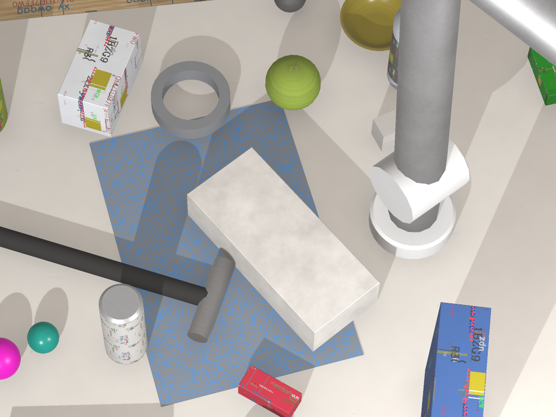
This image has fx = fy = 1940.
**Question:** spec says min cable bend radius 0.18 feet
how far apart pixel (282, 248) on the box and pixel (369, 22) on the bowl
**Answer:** Roughly 1.3 feet in a straight line.

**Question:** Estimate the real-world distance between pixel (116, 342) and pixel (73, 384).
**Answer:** About 0.3 feet, straight-line.

